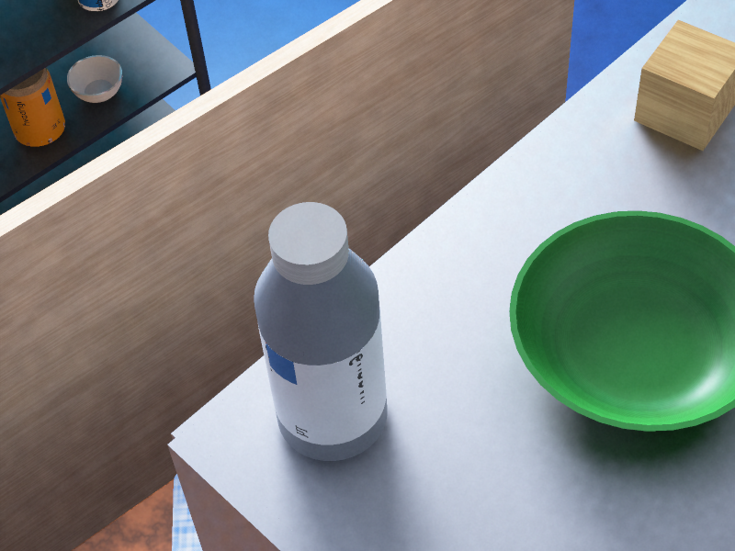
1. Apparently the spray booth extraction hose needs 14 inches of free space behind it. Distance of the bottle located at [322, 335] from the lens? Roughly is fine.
23 inches
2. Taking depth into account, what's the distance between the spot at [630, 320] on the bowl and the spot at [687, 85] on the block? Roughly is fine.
5 inches
